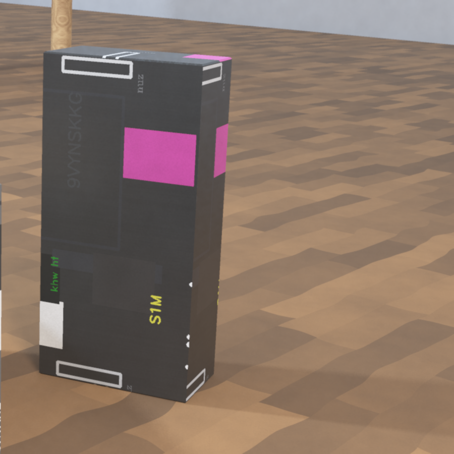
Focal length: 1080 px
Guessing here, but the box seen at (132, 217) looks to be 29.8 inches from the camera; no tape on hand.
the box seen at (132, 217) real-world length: 6.9 inches.
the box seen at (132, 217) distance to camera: 21.3 inches.
